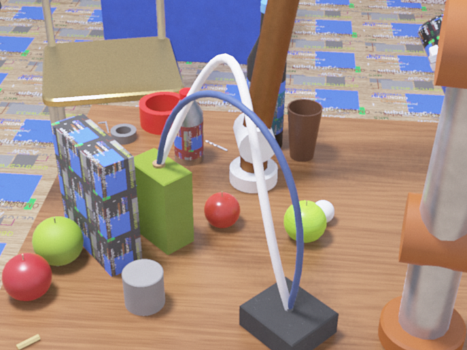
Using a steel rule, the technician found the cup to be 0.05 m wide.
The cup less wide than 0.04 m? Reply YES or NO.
NO
